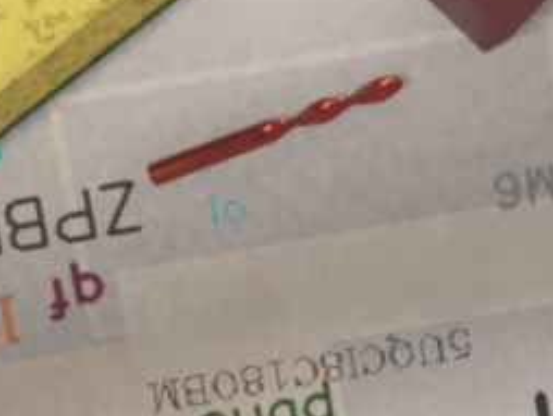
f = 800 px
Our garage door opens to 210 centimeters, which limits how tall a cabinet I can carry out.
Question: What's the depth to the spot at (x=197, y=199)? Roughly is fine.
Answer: 23 centimeters

